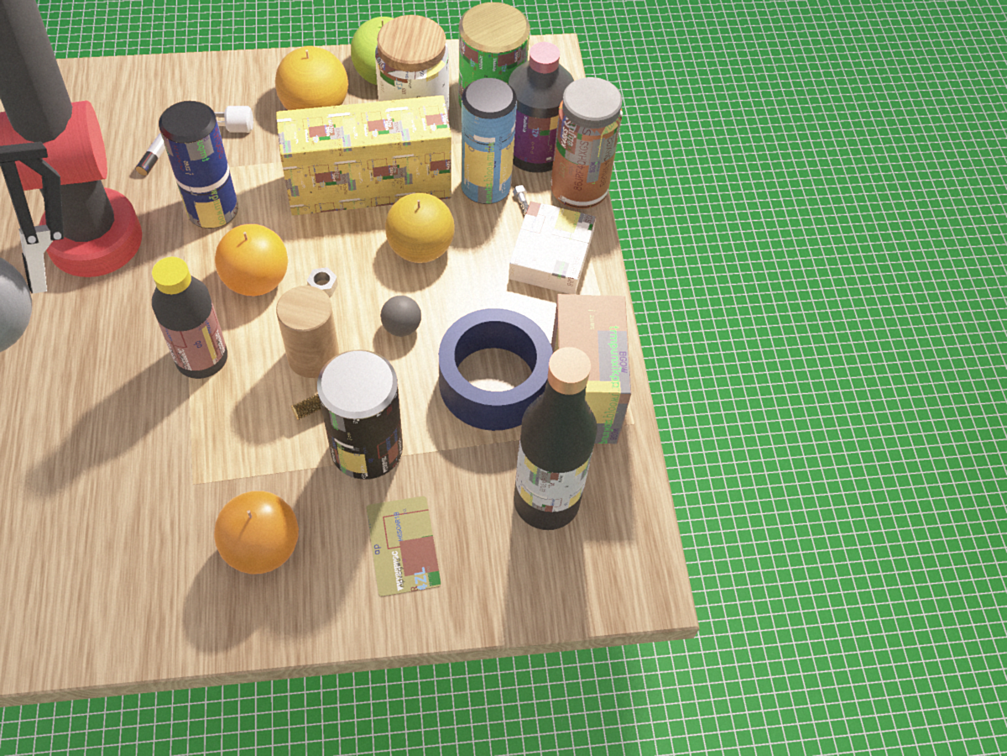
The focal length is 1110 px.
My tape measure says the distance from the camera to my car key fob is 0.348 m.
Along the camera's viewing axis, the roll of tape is 1.061 m out.
